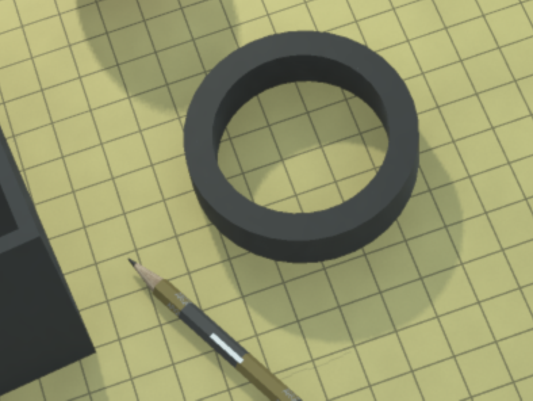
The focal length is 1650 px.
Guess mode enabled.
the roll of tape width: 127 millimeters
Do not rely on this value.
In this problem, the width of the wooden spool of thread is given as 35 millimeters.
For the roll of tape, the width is 99 millimeters.
